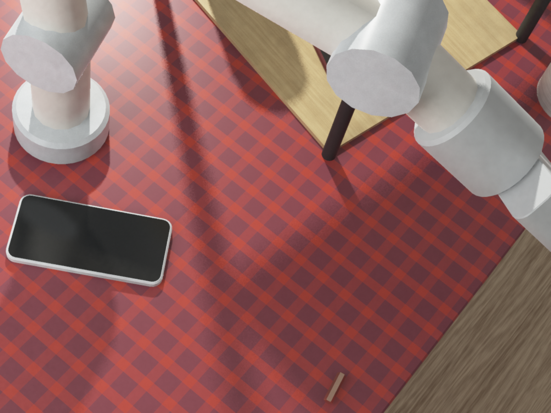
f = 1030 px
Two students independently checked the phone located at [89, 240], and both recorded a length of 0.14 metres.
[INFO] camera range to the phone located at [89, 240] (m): 0.93
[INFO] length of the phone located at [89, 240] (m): 0.14
